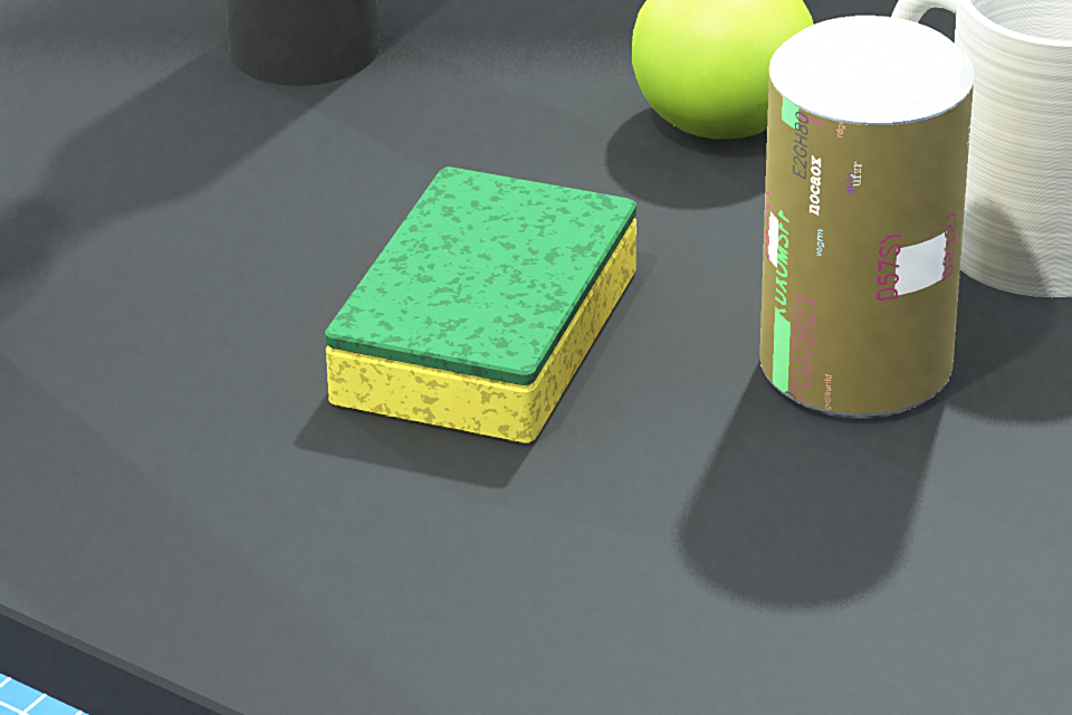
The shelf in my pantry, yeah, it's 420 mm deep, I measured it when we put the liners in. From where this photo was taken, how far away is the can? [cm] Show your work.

Real size ~ 6.5 cm
Edges: (765, 210), (963, 224)
Apparent size = sqrt((963 - 765)**2 + (224 - 210)**2) = 198 px
Focal length ~ 3360 px
Distance from the camera = focal length * real size / apparent size = 3360 * 6.5 / 198 = 110.3 cm
